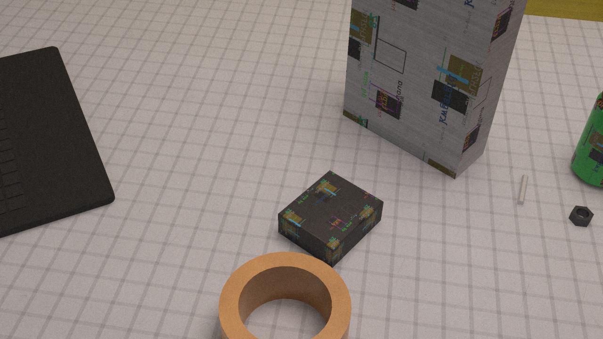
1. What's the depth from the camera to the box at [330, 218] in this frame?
Approximately 611 millimeters.
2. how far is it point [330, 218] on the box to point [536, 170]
It comes to 254 millimeters.
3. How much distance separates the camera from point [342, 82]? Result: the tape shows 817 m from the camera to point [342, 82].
It looks closer to 817 millimeters, so I'd double-check that 817 m.
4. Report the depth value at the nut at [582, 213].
The depth is 655 millimeters.
